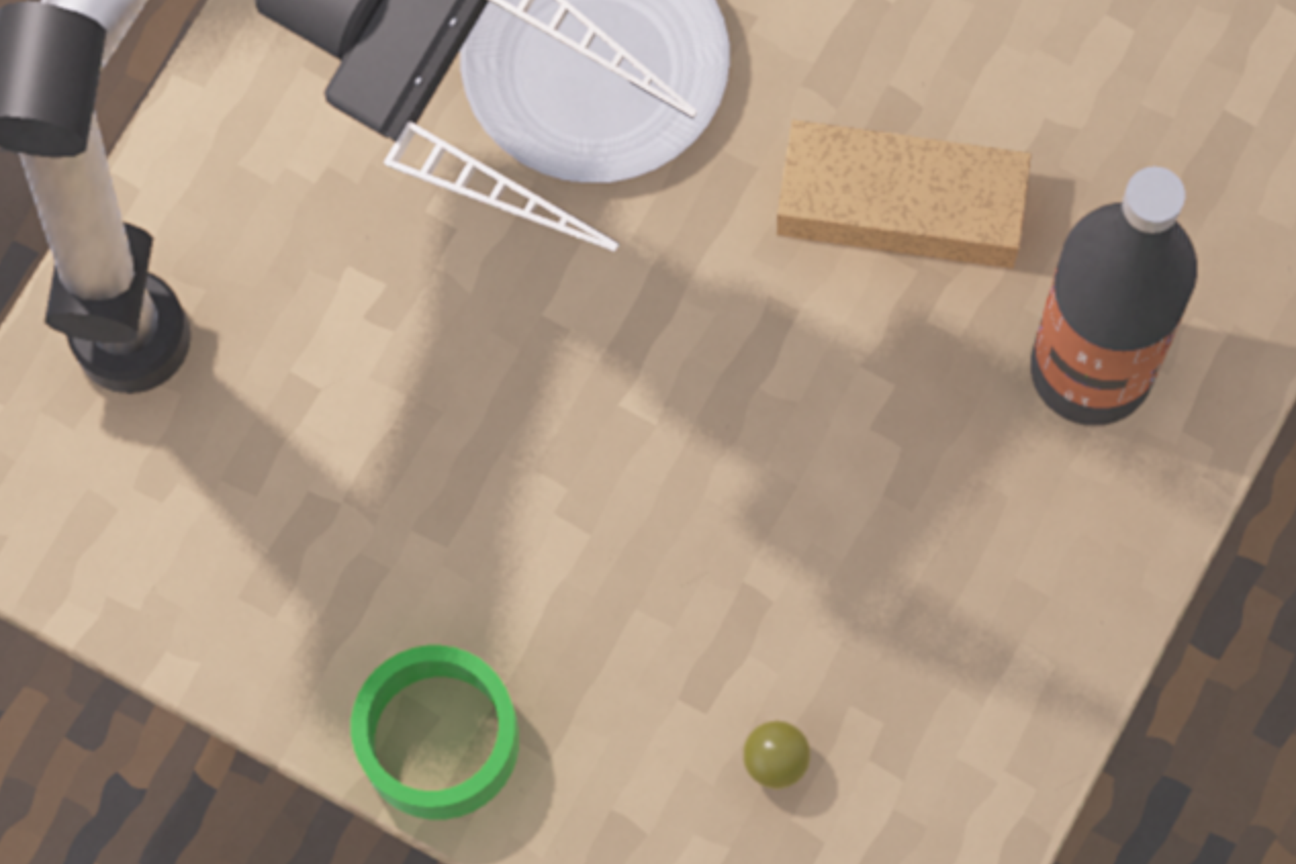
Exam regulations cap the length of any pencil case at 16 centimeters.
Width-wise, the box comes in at 7 centimeters.
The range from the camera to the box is 198 centimeters.
